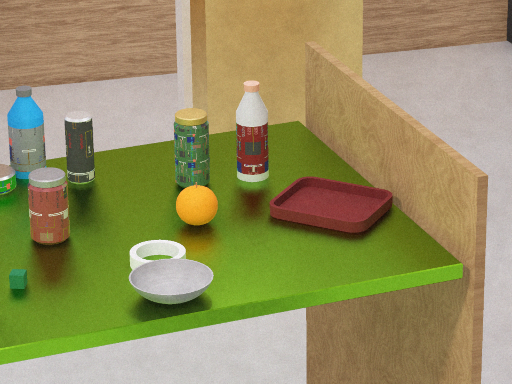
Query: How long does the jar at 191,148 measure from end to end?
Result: 0.15 m.
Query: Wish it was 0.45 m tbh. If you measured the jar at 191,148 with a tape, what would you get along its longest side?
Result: 0.15 m.
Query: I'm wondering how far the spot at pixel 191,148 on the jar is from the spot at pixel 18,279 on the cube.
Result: 0.51 m.
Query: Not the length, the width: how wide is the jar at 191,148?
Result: 0.06 m.
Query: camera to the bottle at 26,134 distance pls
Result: 3.89 m.
